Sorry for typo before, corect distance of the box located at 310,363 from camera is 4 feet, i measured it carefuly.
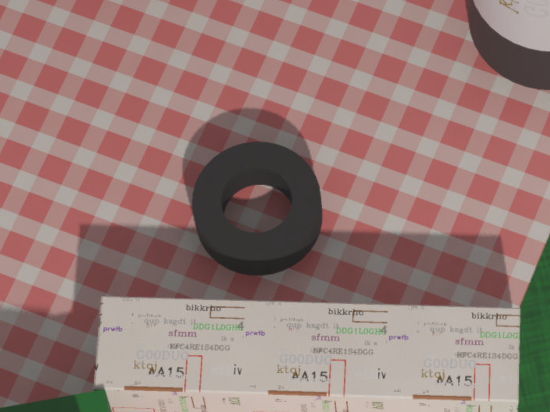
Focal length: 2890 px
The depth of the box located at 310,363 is 4 feet.
